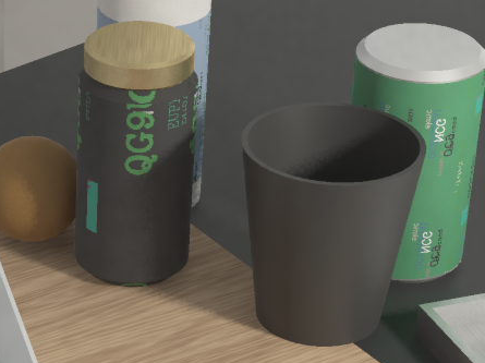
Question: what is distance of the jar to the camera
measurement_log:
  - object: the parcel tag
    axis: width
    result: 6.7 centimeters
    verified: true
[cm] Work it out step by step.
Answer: Actual span ≈ 5.9 cm
Edge pixels: (77, 151), (193, 155)
Span in pixels = √((193 - 77)² + (155 - 151)²) = 116 px
Focal length ≈ 2270 px
Depth = focal length × actual span / span in pixels = 2270 × 5.9 / 116 = 115.5 cm
